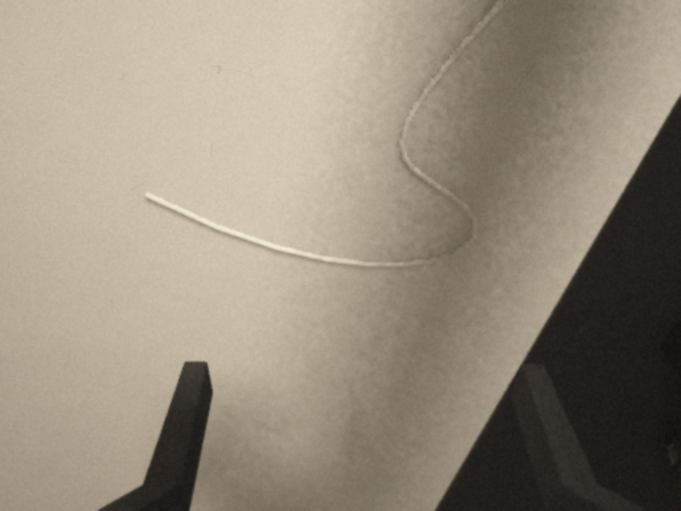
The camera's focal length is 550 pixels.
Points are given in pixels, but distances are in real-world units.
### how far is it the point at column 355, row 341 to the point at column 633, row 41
9.7 inches

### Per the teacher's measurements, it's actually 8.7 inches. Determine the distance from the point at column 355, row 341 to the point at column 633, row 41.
8.7 inches

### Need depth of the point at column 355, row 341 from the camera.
13.9 inches

